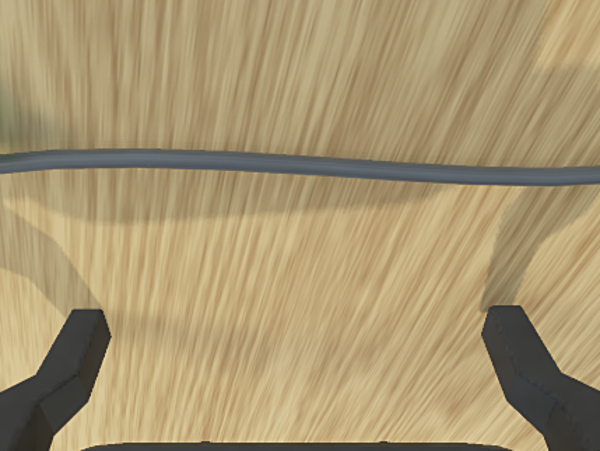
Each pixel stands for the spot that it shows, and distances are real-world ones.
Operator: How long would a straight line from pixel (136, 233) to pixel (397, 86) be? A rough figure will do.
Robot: I get 7 centimeters.
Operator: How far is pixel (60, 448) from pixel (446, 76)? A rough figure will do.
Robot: About 18 centimeters, straight-line.
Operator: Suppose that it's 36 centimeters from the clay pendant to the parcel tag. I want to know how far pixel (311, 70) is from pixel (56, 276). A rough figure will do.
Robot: I'd say 9 centimeters.
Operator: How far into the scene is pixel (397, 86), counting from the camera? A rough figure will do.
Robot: That's 11 centimeters.
